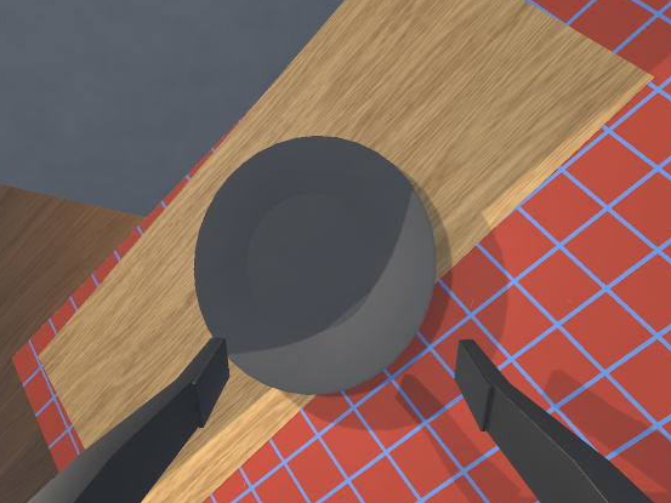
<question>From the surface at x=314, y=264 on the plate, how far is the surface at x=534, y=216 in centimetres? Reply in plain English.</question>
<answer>I'd say 17 centimetres.</answer>
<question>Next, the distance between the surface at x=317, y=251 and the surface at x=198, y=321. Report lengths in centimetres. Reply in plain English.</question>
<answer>Estimated: 14 centimetres.</answer>
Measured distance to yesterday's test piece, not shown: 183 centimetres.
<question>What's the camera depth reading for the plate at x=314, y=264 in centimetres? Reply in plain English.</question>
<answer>I'd estimate 27 centimetres.</answer>
